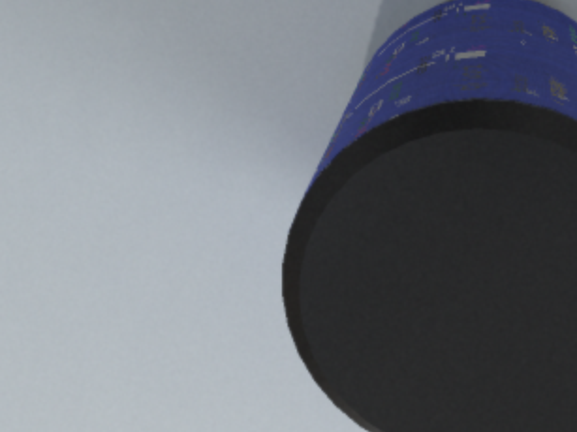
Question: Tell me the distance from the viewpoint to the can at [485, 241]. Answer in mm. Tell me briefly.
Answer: Depth: 201 mm.

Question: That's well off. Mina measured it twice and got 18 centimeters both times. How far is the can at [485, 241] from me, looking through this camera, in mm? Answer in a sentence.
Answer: It's 180 mm.

